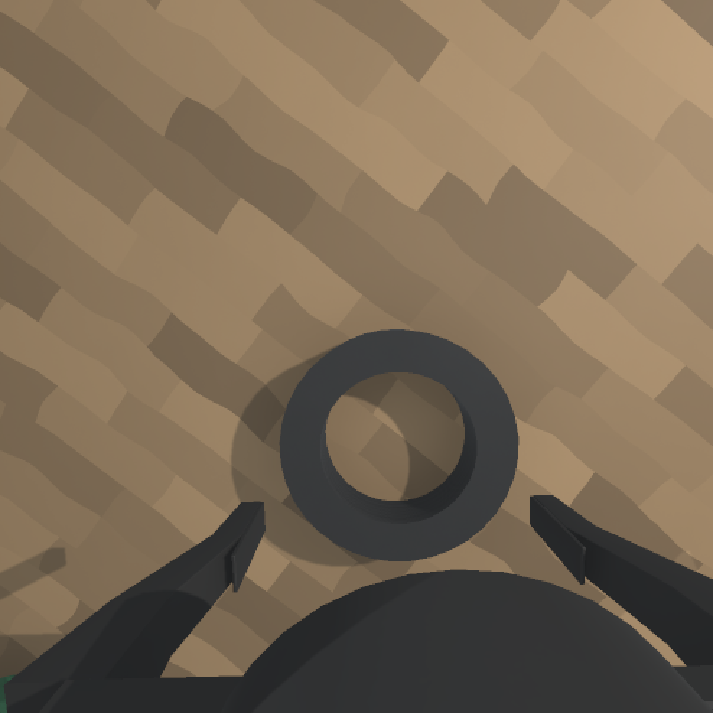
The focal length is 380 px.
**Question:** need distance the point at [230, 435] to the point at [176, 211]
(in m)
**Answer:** 0.122

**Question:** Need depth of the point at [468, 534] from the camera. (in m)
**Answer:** 0.185

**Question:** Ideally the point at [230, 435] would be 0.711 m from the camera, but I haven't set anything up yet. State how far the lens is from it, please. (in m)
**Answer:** 0.21

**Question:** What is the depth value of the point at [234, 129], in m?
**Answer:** 0.195

